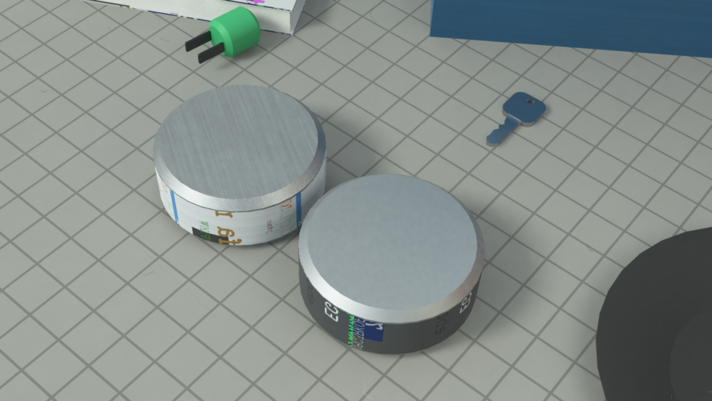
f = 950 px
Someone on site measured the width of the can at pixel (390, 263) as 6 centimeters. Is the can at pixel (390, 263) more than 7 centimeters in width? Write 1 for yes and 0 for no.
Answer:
0
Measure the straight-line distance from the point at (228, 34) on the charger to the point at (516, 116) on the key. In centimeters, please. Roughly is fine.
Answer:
Around 12 centimeters.
